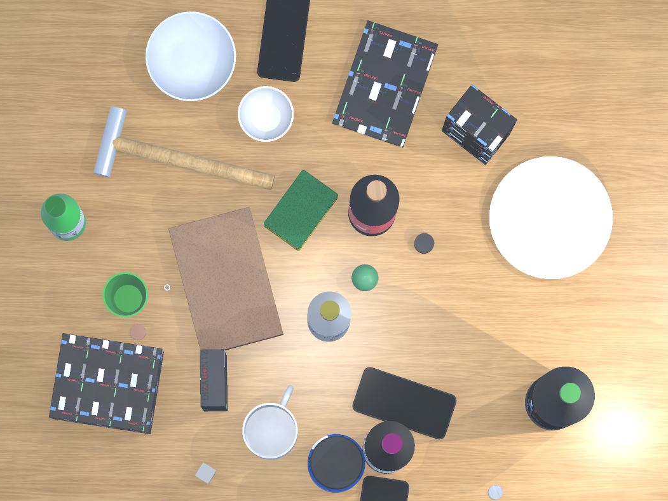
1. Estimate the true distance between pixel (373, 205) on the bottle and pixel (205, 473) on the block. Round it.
Around 0.5 m.
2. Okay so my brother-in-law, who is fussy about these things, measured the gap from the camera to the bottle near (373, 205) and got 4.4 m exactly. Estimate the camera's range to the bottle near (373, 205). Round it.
4.4 m, as you mentioned.
